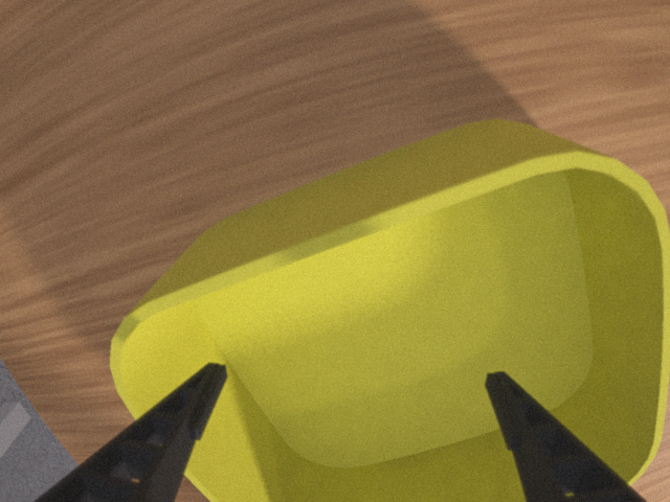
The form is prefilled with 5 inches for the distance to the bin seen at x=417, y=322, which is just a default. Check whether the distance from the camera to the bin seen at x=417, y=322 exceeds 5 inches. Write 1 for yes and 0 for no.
1
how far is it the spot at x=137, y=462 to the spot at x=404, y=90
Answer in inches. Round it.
I'd say 5 inches.
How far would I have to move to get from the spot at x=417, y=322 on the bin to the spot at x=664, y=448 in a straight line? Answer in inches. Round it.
I get 8 inches.
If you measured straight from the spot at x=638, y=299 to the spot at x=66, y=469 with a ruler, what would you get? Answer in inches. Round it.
It's about 83 inches.
